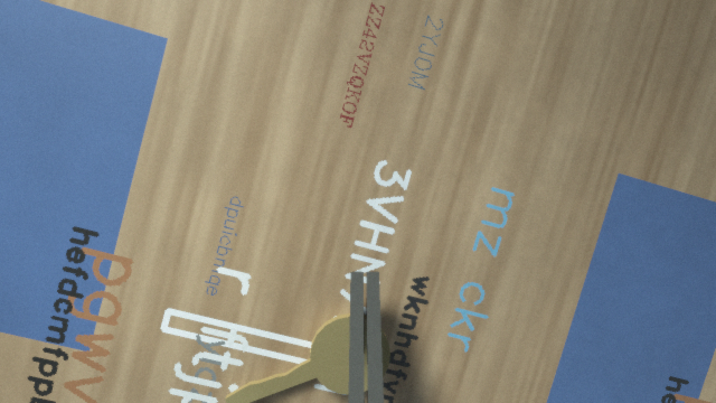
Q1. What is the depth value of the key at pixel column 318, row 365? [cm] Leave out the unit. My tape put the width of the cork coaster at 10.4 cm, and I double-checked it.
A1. 15.7

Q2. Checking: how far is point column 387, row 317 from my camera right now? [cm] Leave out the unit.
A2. 16.1

